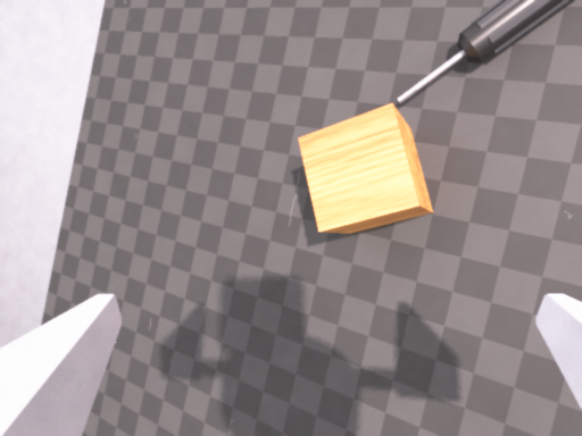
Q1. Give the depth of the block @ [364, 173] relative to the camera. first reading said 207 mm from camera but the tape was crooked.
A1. 183 mm

